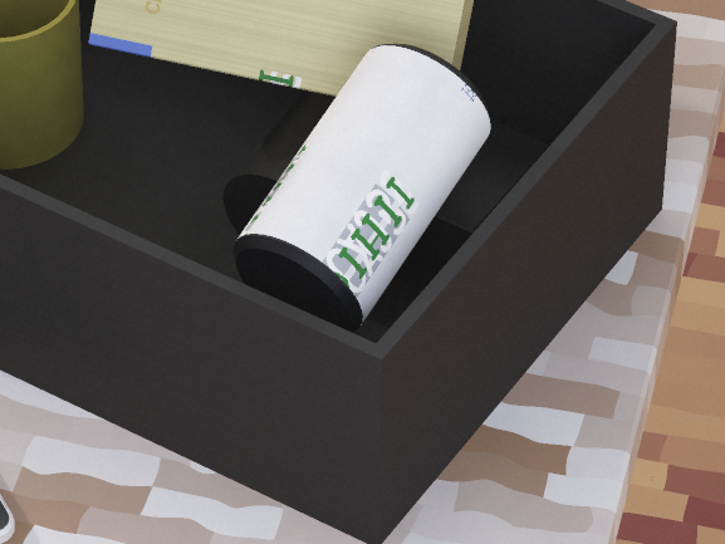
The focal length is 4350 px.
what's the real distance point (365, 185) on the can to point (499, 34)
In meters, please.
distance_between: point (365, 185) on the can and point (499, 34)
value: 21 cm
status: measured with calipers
0.21 m
